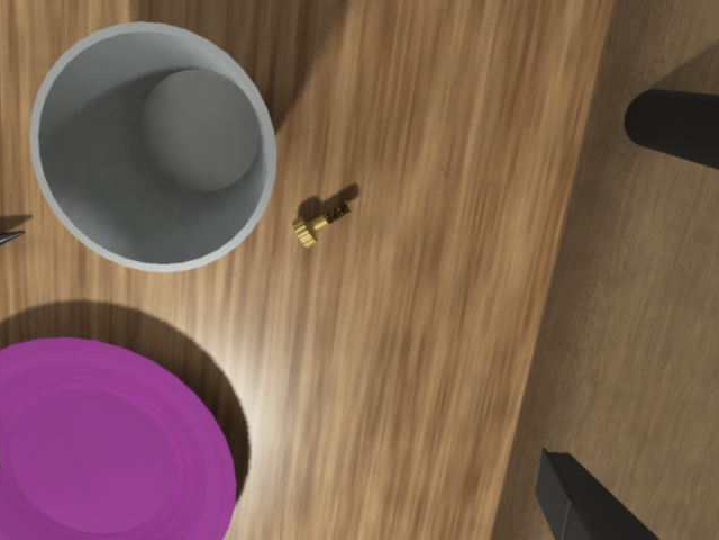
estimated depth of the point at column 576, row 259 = 1.137 meters.
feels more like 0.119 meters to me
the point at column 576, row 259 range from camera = 1.137 meters.
